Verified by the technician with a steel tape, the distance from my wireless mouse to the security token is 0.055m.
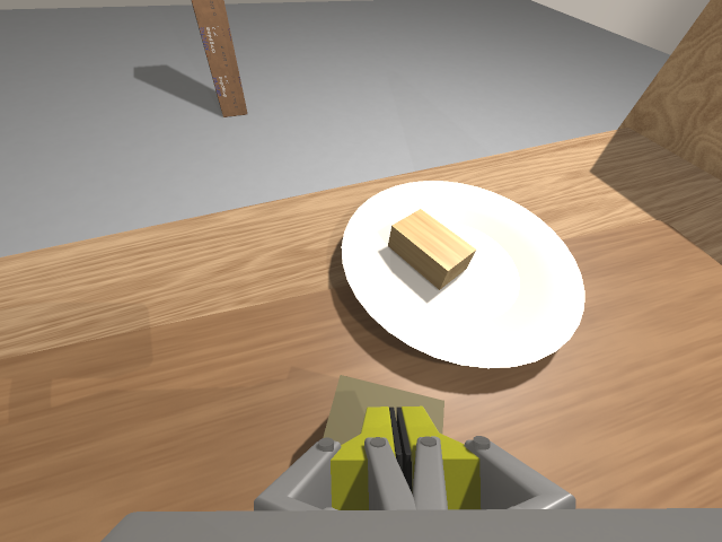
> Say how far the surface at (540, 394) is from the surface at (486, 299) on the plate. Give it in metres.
0.078m
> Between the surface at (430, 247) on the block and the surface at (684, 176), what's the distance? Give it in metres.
Approximately 0.41m.
